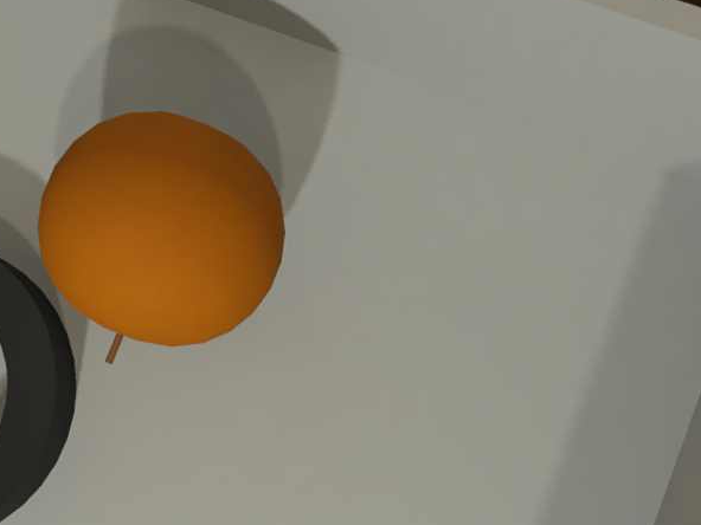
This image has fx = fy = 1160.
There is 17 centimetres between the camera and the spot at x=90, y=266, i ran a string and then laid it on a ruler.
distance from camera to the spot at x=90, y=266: 17 centimetres.
